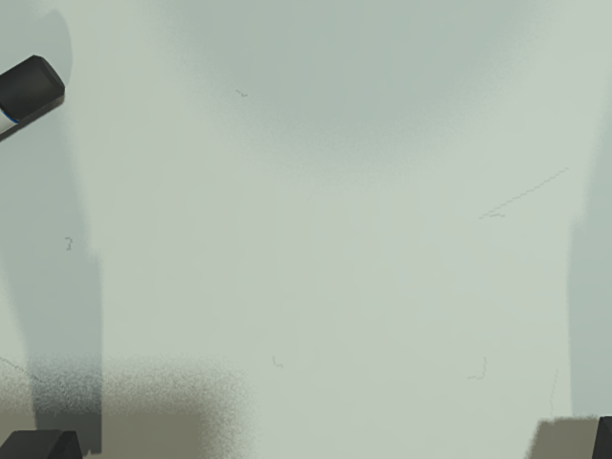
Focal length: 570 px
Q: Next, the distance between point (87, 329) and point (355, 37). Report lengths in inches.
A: 3.2 inches
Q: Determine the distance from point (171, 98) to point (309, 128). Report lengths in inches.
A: 1.2 inches
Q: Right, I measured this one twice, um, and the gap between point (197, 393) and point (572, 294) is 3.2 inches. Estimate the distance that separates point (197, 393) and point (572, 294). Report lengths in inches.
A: 3.2 inches
